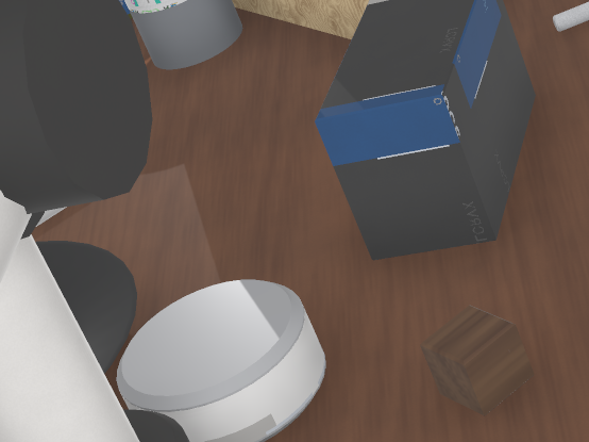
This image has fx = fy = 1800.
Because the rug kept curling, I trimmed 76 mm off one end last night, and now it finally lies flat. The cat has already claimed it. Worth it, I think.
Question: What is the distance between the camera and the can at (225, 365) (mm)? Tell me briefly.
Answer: Maybe 737 mm.

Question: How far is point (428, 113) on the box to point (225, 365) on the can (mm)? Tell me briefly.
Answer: Looks like 142 mm.

